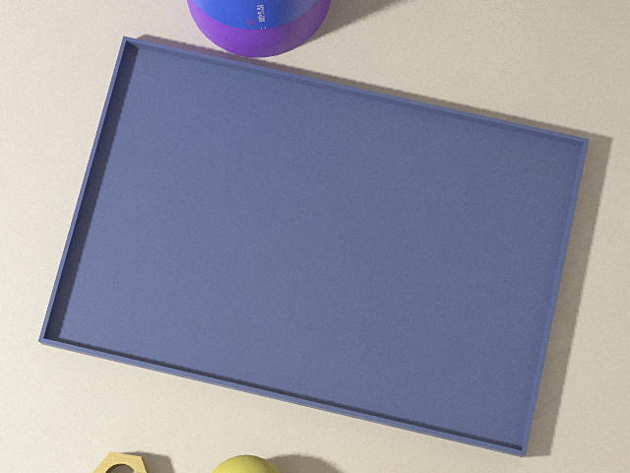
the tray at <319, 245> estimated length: 24 cm
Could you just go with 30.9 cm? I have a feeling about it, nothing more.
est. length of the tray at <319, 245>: 24 cm
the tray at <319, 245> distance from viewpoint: 69.6 cm
